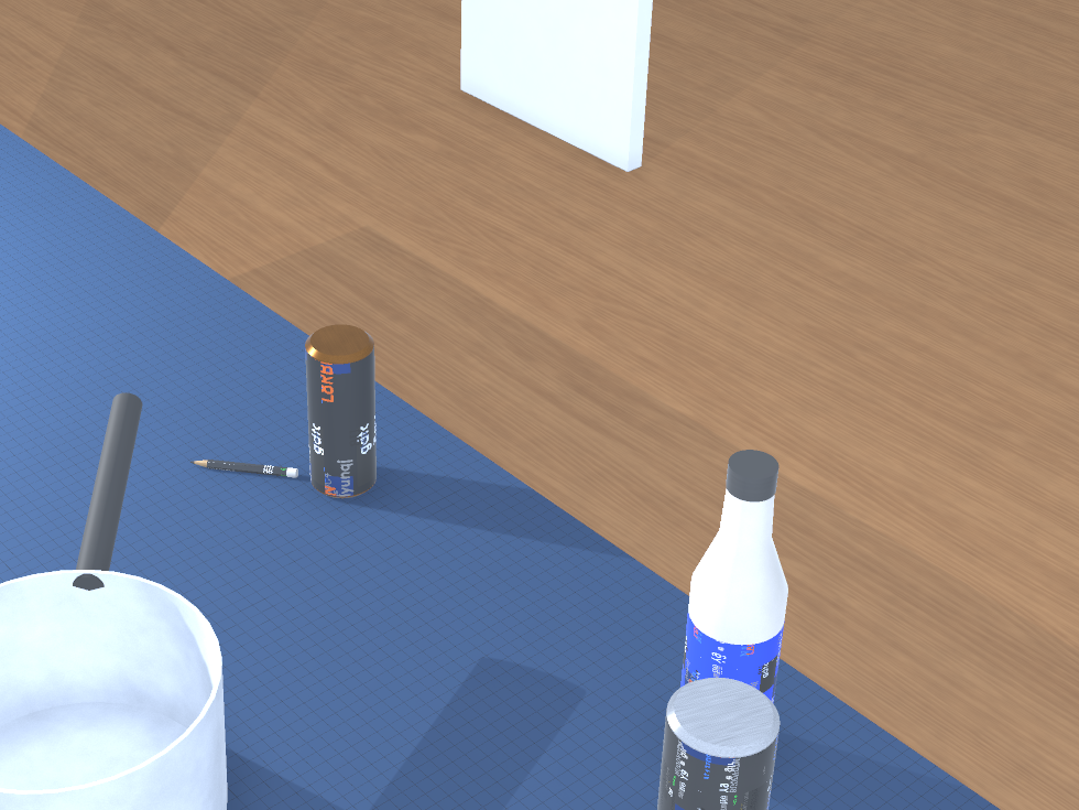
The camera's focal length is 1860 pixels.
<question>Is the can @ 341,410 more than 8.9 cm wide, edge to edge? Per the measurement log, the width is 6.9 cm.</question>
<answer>No.</answer>
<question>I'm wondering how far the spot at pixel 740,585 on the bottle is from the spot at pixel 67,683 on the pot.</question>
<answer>62.2 cm.</answer>
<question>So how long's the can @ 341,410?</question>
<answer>18.9 cm.</answer>
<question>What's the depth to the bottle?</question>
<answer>154 cm.</answer>
